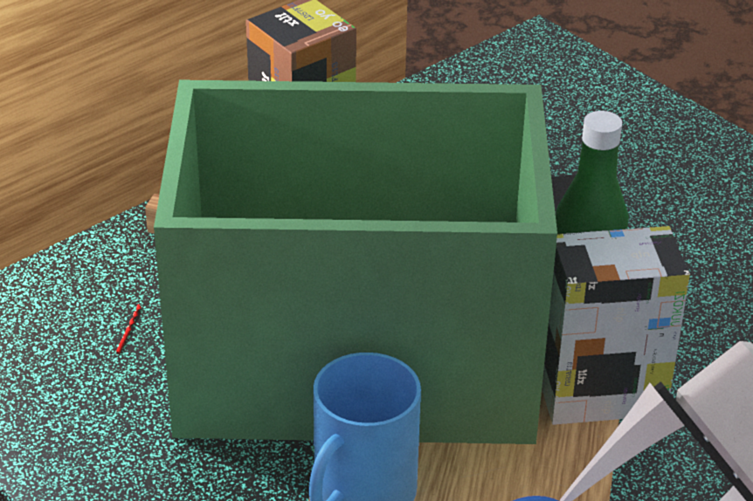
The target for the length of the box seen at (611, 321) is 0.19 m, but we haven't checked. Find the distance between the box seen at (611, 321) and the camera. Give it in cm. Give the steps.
Real span ≈ 16.4 cm
Endpoints: (607, 419), (625, 230)
Apparent span = √((625 - 607)² + (419 - 230)²) = 190 px
Focal length ≈ 1760 px
Depth = focal length × real span / apparent span = 1760 × 16.4 / 190 = 151.9 cm
